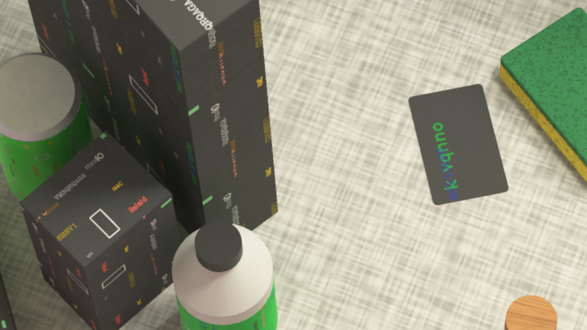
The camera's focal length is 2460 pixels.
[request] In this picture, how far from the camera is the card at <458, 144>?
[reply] 174 centimeters
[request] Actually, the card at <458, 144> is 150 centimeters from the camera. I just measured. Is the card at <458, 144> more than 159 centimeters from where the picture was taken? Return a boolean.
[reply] False
